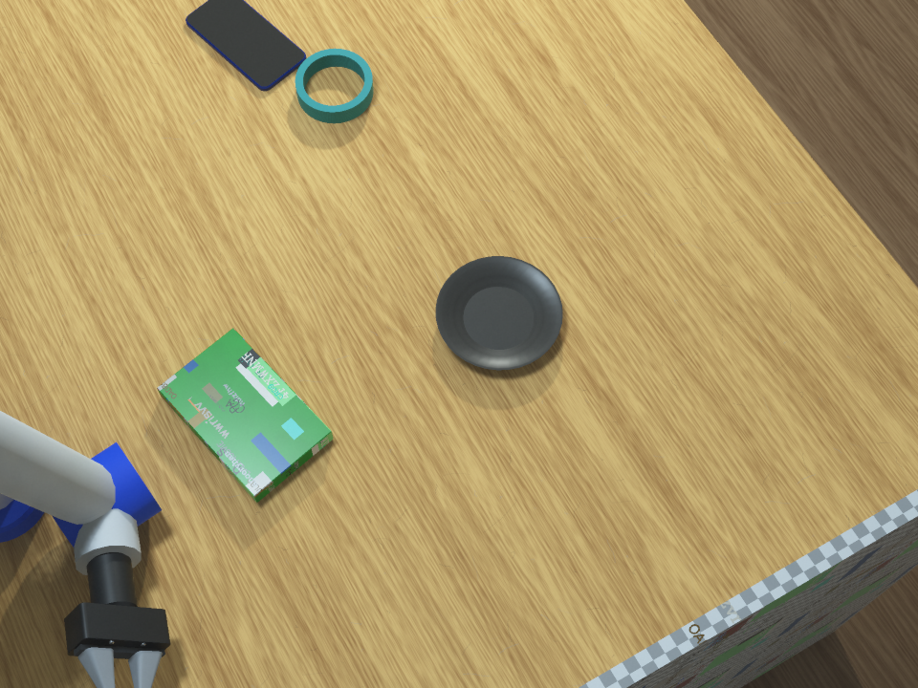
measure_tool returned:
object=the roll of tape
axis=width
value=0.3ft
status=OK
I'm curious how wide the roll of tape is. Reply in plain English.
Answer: The width of the roll of tape is 0.3ft.
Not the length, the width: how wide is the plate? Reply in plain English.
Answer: Measured across, the plate comes to 0.5ft.
